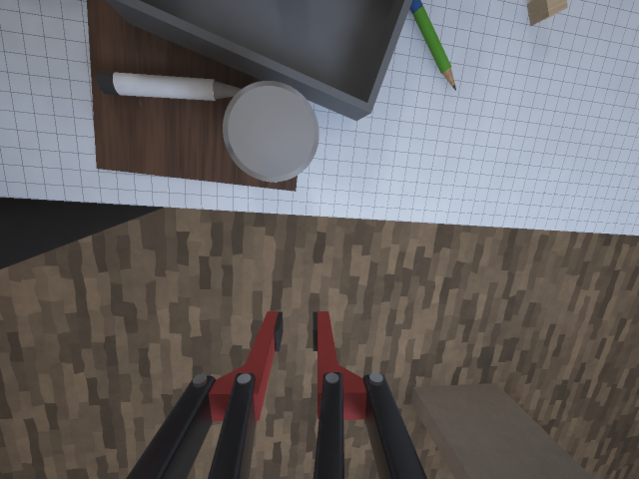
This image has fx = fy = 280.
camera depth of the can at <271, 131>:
19.1 centimeters
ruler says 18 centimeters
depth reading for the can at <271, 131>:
18 centimeters
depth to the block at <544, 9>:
28.3 centimeters
